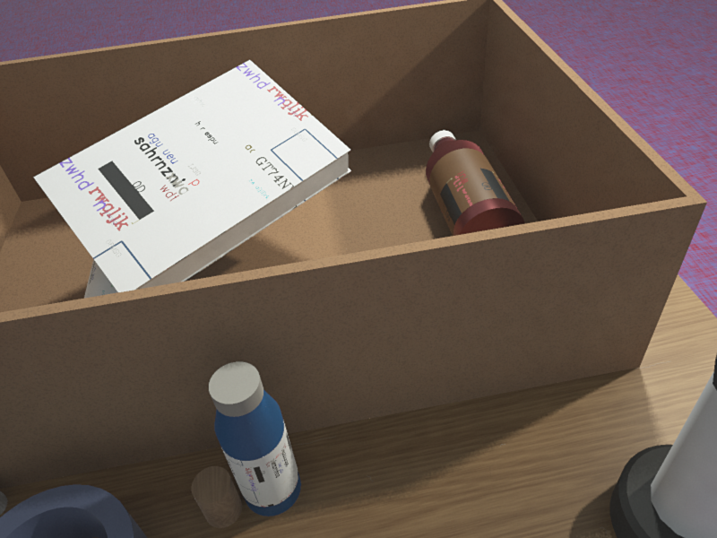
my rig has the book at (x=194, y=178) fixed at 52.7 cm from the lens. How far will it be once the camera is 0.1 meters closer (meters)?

0.427 meters

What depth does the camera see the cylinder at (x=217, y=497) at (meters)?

0.395 meters

